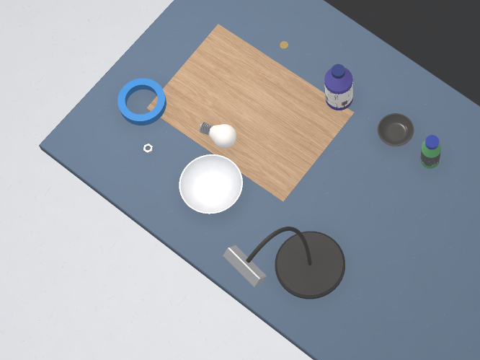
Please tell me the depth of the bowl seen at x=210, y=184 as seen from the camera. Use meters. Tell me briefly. Depth: 2.98m.
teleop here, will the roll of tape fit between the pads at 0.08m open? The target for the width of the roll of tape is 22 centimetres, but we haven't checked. No
